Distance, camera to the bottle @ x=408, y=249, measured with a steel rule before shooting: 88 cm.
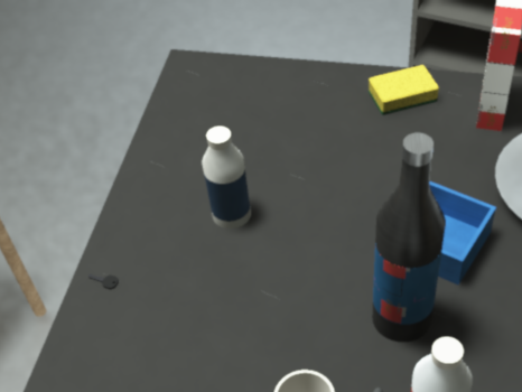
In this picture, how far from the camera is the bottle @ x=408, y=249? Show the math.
Distance from the camera ≈ 88.0 cm (from the question)
No estimate is needed, so the answer is 88.0 cm.
